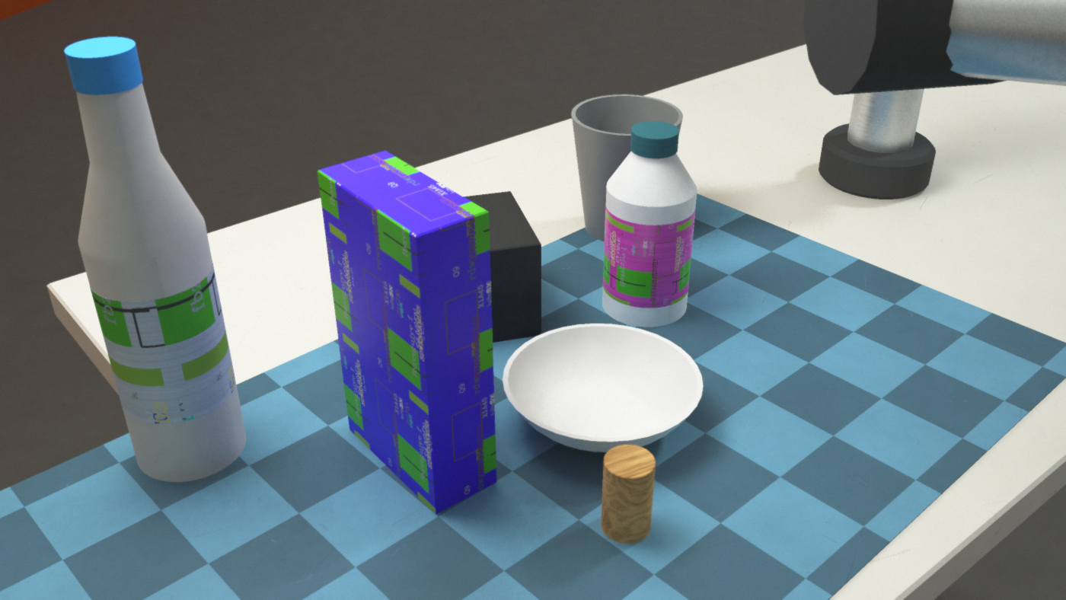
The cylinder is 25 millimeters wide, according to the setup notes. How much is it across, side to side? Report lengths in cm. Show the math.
Real size ≈ 2.5 cm (given)
Answer: 2.5 cm
